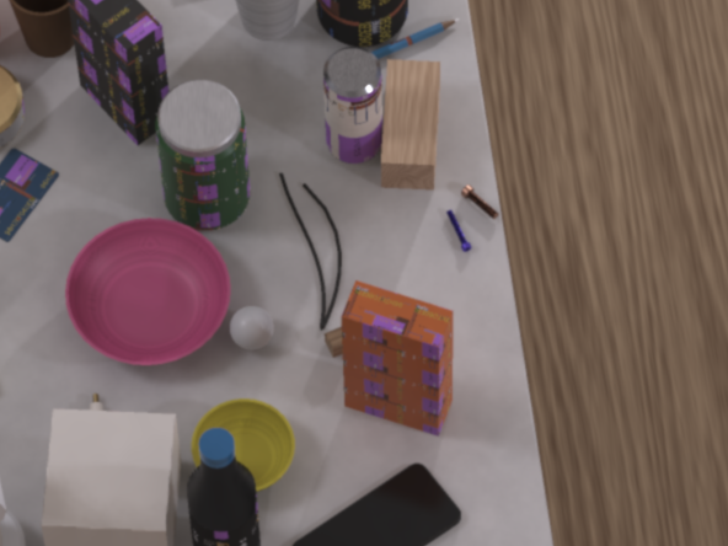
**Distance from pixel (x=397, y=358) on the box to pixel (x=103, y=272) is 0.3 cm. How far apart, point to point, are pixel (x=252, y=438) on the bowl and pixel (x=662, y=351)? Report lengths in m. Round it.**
1.2 m

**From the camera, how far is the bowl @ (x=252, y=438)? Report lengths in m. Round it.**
3.9 m

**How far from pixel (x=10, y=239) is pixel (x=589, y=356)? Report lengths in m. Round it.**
1.2 m

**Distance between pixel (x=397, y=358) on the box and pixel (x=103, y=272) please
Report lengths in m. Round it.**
I think there's been a mix-up: it looks like 0.3 m, not 0.3 cm.

